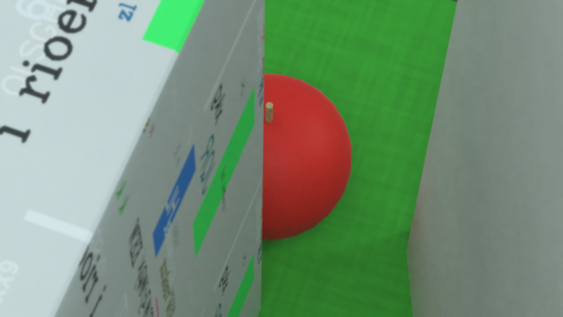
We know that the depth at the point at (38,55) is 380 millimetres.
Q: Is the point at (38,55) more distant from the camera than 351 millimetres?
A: yes
